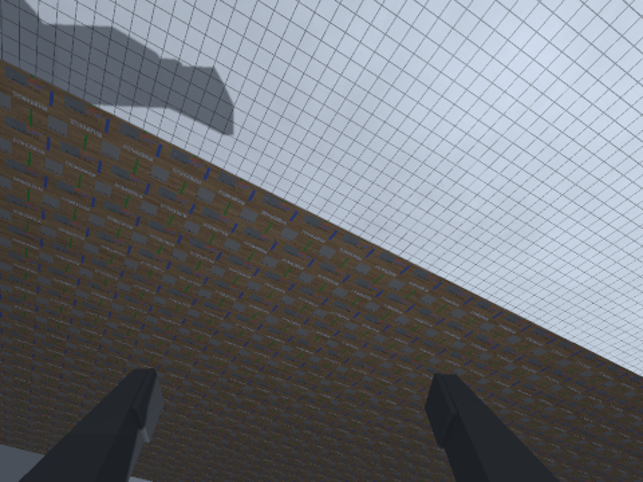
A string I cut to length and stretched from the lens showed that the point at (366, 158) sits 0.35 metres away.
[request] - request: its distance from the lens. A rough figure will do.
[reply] That's 0.35 metres.
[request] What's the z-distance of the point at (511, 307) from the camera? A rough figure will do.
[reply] That's 0.48 metres.
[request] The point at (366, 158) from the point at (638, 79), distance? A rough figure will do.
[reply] Straight line: 0.22 metres.
